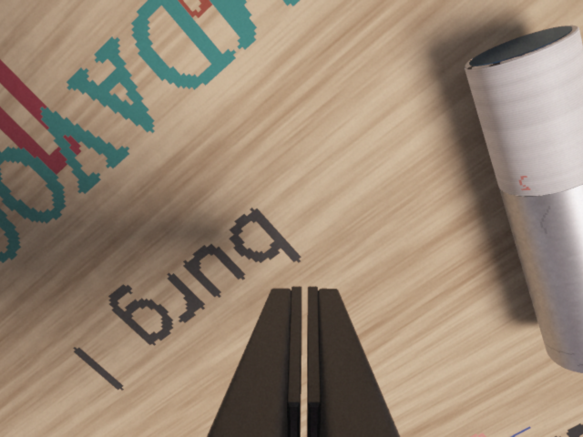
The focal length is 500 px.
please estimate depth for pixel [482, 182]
10.2 centimeters
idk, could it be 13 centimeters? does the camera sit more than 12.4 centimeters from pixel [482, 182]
no
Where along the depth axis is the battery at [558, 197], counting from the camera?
8.3 centimeters
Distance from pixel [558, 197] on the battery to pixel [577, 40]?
2.5 centimeters
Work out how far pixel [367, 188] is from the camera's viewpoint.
10.4 centimeters
